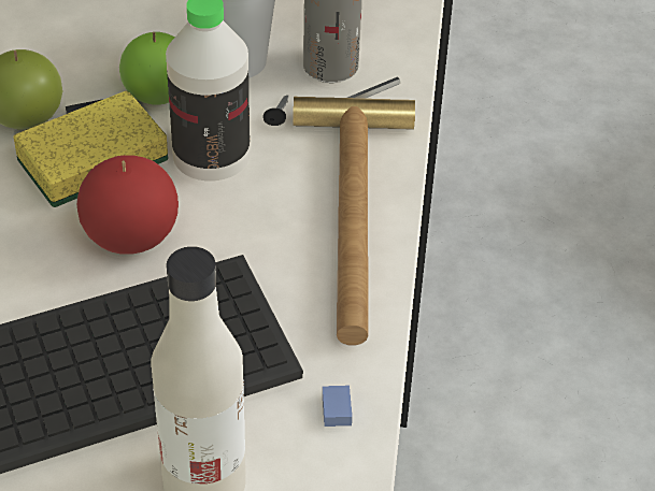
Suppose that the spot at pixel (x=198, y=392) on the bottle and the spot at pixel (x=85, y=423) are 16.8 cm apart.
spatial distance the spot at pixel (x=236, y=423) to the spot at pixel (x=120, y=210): 25 cm.
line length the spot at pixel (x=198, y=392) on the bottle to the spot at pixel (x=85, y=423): 16.8 cm.
